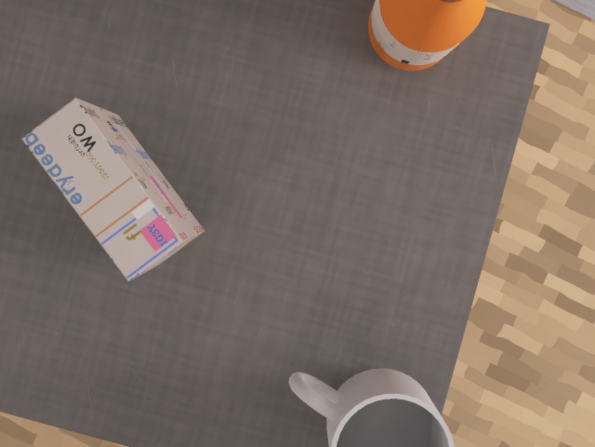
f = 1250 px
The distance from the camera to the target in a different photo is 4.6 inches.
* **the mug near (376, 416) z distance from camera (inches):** 33.7
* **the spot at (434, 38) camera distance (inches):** 27.7
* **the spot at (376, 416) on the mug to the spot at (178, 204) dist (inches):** 7.9
